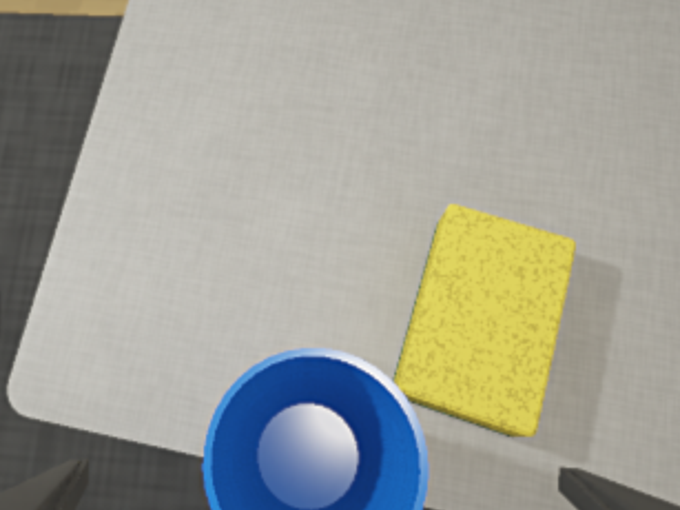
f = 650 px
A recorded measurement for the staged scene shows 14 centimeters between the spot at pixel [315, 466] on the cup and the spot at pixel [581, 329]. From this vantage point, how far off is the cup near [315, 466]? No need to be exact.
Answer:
29 centimeters from the camera.
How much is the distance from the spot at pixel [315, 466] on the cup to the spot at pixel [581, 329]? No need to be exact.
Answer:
Straight line: 14 centimeters.
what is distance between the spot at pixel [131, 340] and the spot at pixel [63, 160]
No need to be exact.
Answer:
It comes to 10 centimeters.
